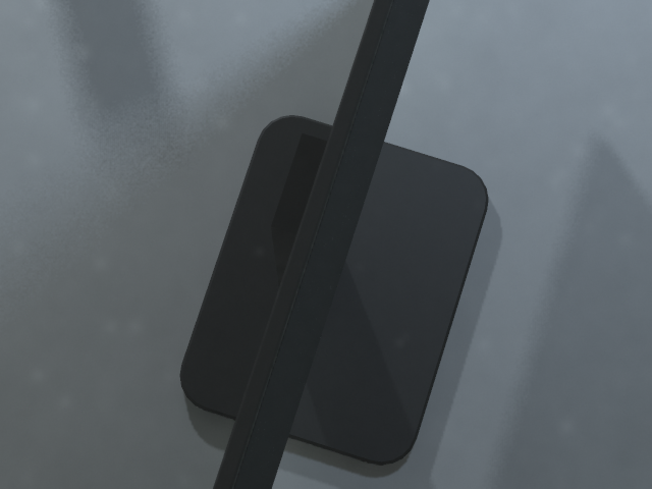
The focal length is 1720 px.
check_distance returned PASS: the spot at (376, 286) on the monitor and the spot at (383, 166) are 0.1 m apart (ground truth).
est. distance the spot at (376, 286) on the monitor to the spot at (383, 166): 0.1 m
